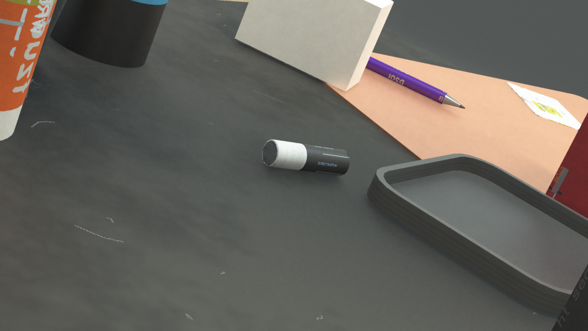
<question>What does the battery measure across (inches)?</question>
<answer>0.5 in</answer>
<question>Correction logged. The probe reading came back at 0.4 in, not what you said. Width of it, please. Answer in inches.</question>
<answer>0.4 in</answer>
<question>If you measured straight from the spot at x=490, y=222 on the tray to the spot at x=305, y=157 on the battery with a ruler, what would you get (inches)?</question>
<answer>3.4 in</answer>
